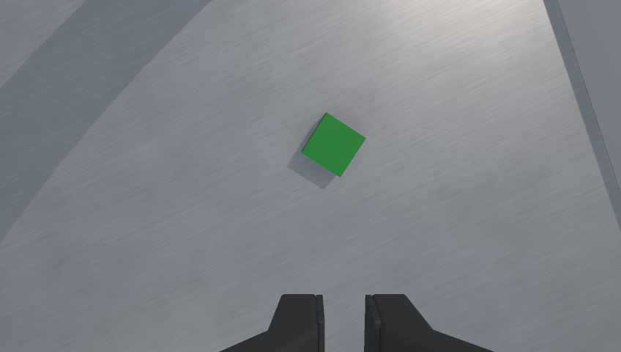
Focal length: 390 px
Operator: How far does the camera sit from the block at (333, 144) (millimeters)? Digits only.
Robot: 376
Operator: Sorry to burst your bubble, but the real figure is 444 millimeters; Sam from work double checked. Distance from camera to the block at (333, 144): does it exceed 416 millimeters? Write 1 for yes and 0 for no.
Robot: 1
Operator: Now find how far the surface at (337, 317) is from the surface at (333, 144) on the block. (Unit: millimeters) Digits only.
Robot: 232
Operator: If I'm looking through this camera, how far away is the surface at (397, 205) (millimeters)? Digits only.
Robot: 489
